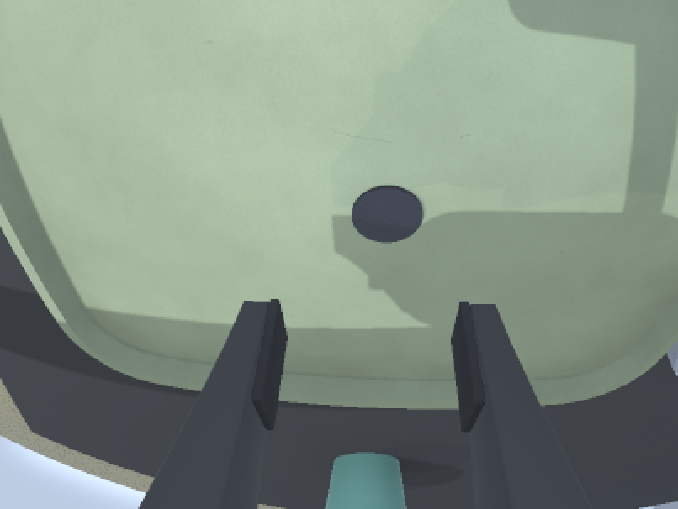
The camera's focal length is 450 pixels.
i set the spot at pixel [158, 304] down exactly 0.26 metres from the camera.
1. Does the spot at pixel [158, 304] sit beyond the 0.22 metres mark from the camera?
yep
